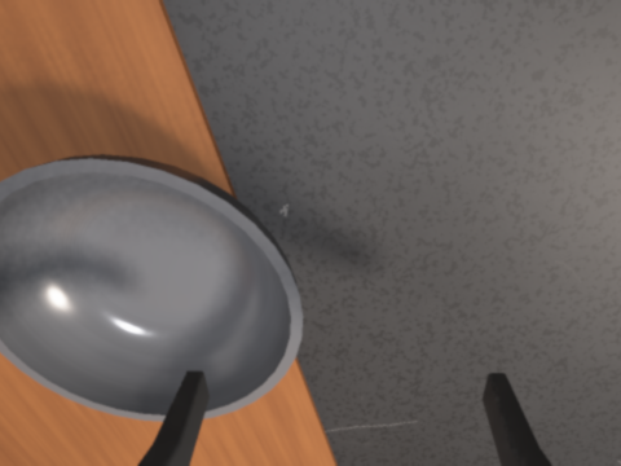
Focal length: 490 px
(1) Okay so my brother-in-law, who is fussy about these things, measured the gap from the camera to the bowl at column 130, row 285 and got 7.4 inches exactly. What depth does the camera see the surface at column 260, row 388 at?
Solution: 6.9 inches
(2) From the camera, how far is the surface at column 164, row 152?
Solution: 6.4 inches
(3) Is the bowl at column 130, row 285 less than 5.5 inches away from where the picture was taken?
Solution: No
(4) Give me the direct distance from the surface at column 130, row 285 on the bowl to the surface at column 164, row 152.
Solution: 2.2 inches
